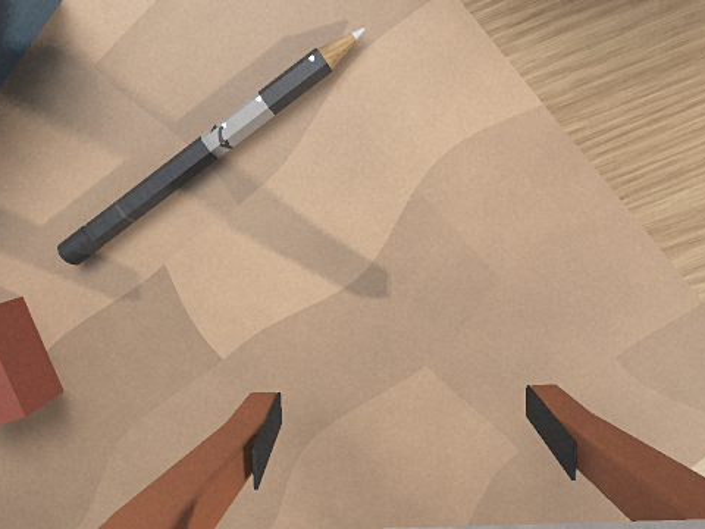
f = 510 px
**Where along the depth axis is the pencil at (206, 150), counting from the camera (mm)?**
183 millimetres.

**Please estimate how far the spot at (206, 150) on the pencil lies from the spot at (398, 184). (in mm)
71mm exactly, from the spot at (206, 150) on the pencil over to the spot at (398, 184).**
71 millimetres.

